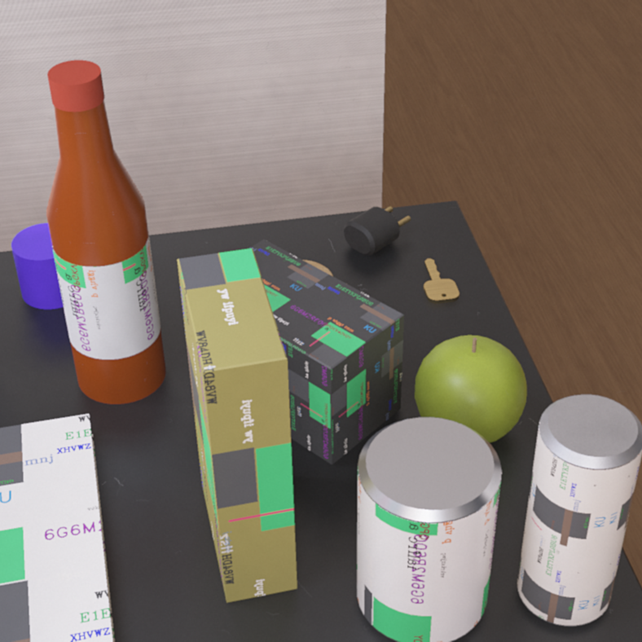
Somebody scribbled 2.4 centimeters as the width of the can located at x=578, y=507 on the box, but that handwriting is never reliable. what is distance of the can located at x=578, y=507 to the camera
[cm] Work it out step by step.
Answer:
Real span ~ 5.1 cm
Edges: (528, 503), (627, 517)
Span in pixels = sqrt((627 - 528)**2 + (517 - 503)**2) = 100 px
Focal length ~ 1220 px
Depth = focal length * real span / span in pixels = 1220 * 5.1 / 100 = 62.2 cm
